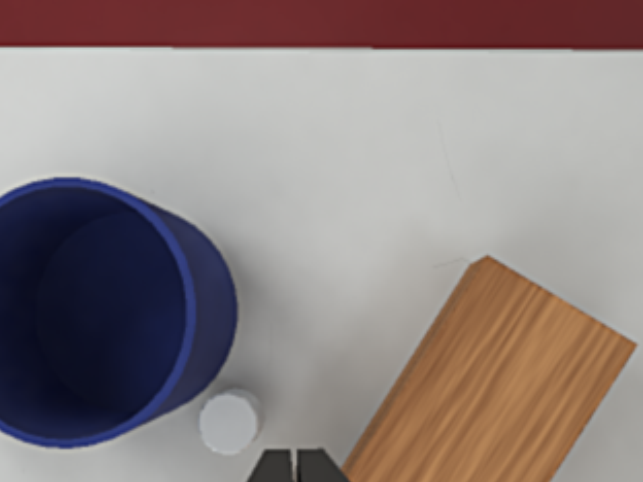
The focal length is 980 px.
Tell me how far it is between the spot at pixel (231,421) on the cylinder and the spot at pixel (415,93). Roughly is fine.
6 in
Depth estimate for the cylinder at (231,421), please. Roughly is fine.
15 in
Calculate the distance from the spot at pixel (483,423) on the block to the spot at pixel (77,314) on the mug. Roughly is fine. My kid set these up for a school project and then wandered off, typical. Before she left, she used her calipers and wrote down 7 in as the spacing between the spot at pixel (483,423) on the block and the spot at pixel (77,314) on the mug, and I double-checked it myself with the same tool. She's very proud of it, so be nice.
7 in
